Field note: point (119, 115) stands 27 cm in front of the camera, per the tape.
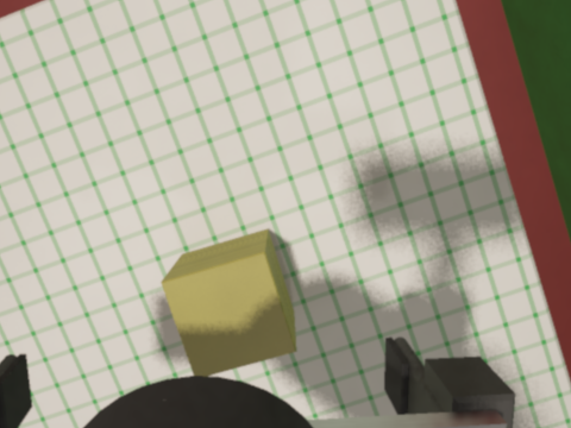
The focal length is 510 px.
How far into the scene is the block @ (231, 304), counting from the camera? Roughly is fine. 24 cm
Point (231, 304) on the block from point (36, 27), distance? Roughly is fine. 18 cm
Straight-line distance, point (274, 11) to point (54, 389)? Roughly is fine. 25 cm
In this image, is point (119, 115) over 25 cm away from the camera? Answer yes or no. Yes
